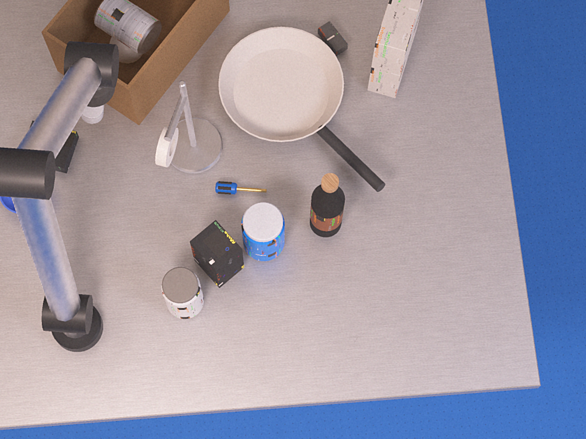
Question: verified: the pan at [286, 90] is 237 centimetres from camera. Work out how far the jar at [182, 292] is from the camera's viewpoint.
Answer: 212 centimetres

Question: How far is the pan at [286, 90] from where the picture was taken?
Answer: 237 centimetres

